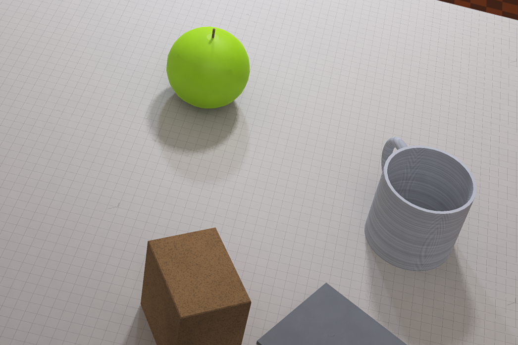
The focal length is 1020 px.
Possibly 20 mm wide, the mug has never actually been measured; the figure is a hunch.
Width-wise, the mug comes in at 83 mm.
